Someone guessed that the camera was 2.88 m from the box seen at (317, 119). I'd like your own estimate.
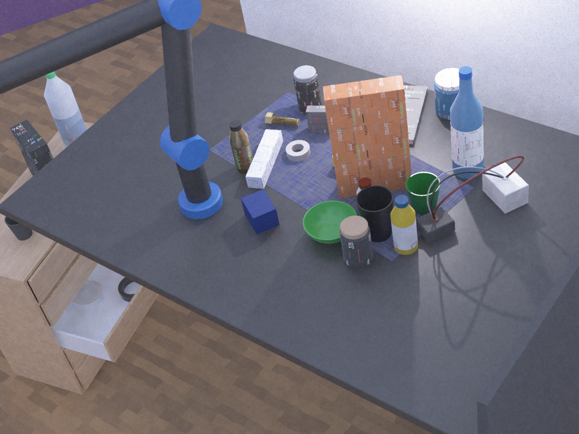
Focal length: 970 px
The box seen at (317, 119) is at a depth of 2.54 m.
